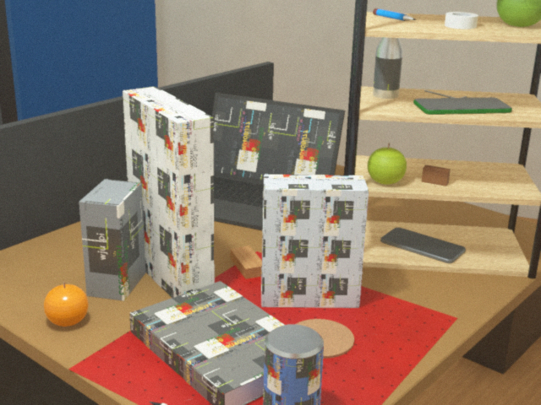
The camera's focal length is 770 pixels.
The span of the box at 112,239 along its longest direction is 19 cm.
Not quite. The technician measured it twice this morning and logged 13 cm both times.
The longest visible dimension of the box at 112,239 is 13 cm.
